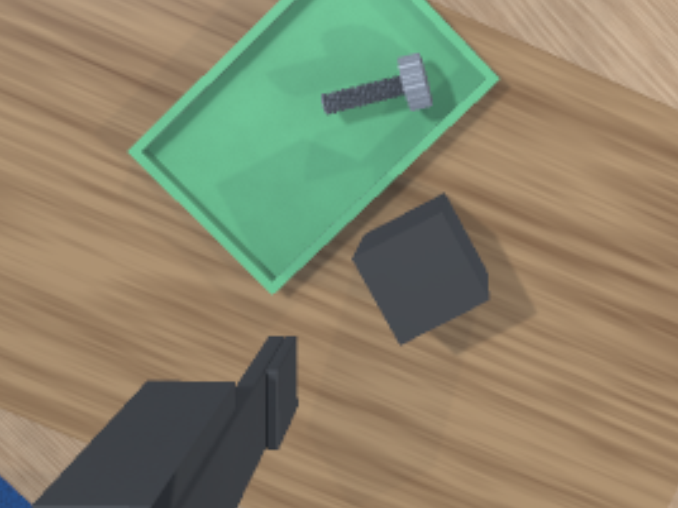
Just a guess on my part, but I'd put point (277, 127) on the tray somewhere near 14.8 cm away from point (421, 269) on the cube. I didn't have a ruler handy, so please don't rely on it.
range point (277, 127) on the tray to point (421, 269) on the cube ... 11.3 cm
